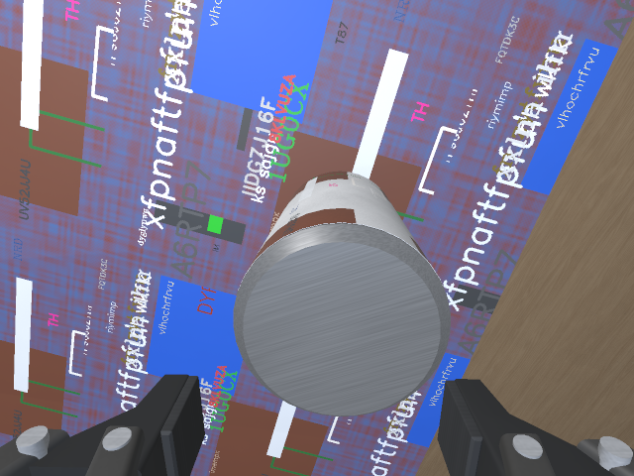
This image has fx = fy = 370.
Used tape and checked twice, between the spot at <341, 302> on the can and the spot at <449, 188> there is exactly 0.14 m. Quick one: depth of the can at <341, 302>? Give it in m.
0.108

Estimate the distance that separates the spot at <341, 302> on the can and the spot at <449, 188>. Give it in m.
0.14

